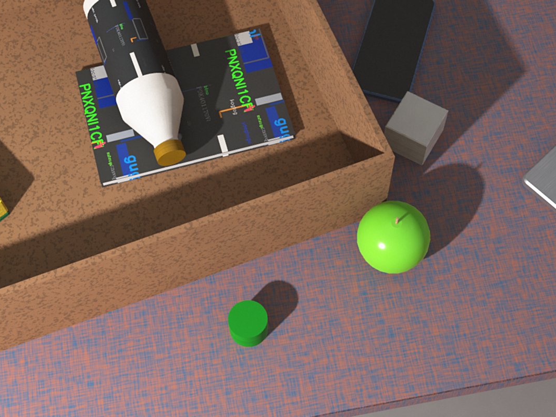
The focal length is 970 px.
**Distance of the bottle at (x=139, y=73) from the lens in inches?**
39.3 inches.

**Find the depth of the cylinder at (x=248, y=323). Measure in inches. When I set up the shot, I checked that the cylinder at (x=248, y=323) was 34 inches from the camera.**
34 inches.

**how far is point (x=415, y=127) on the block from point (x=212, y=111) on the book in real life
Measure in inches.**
8 inches.

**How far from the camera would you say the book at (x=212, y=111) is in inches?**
38.4 inches.

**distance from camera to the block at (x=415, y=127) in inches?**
36.7 inches.

